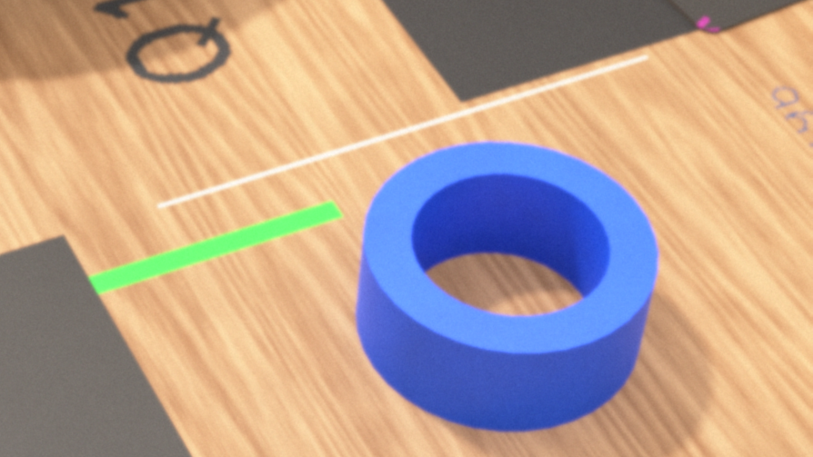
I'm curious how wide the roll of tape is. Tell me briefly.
The true width of the roll of tape is 4.6 cm.
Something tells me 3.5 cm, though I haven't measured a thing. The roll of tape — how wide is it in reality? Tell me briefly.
The width across the roll of tape works out to 4.6 cm.
